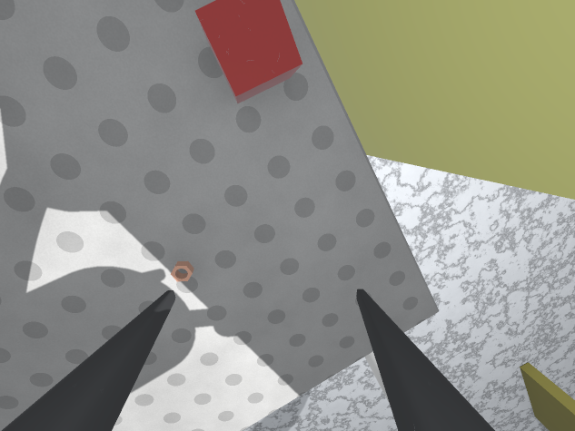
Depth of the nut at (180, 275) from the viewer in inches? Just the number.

5.1

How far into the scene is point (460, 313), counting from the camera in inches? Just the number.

42.6

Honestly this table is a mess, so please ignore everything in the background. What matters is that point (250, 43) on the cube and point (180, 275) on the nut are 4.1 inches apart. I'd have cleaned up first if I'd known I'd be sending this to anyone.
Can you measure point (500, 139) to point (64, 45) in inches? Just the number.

11.6

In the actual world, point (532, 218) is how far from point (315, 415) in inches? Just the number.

46.6

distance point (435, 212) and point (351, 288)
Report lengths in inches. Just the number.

31.6

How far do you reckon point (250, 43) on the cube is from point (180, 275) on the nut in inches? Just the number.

4.1

